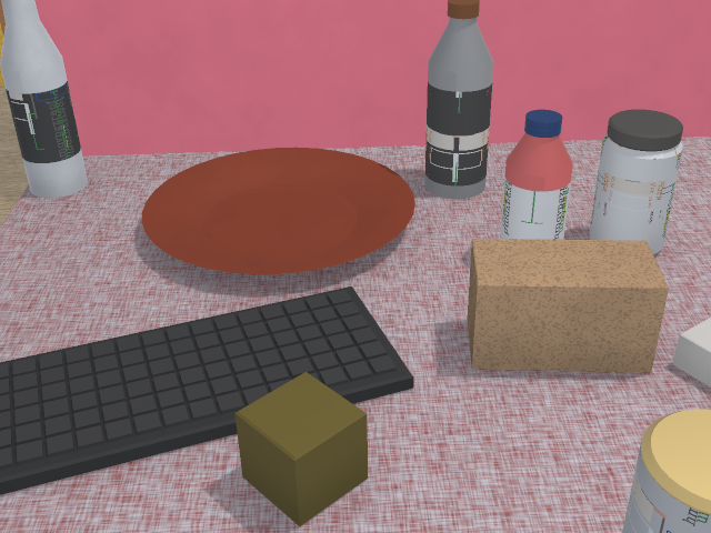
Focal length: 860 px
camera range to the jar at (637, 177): 28.8 in
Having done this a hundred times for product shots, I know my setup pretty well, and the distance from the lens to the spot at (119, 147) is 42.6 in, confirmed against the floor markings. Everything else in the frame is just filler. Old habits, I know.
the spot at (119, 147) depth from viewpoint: 42.6 in
